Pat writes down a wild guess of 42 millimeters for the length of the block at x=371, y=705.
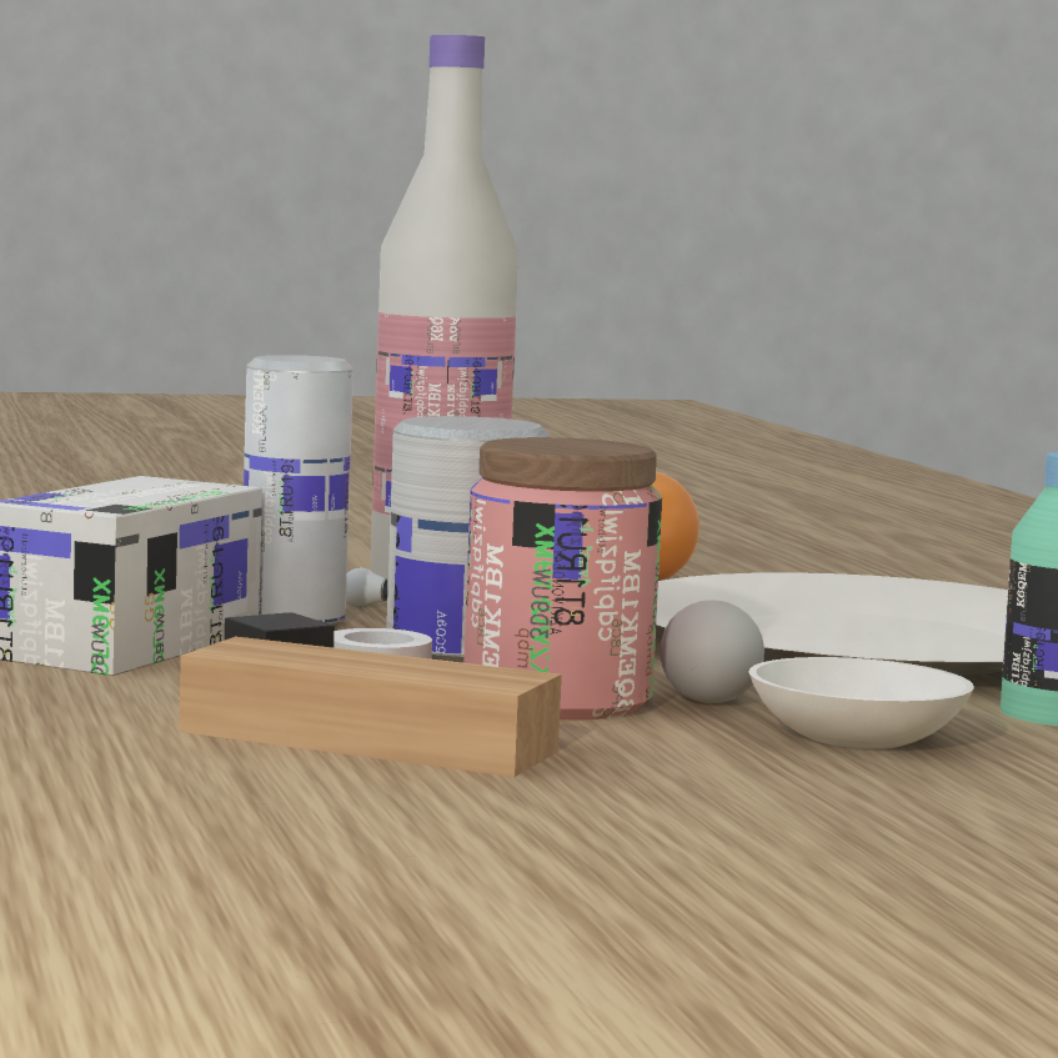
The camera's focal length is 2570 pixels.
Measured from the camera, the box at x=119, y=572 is 1150 millimeters away.
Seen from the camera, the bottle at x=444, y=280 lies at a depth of 1384 millimeters.
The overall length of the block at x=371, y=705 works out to 153 millimeters.
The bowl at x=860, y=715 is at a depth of 1026 millimeters.
